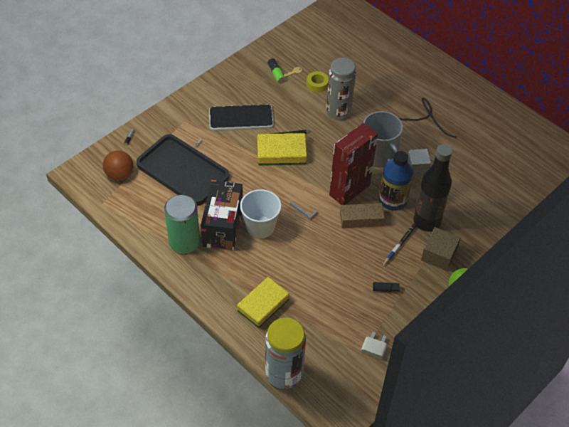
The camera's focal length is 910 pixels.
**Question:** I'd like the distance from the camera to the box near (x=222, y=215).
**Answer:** 1.87 meters.

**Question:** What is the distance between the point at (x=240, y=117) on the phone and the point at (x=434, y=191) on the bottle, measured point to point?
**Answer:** My estimate is 0.53 meters.

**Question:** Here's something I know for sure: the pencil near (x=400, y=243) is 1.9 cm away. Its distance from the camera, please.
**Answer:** It looks closer to 1.92 meters, so I'd double-check that 1.9 cm.

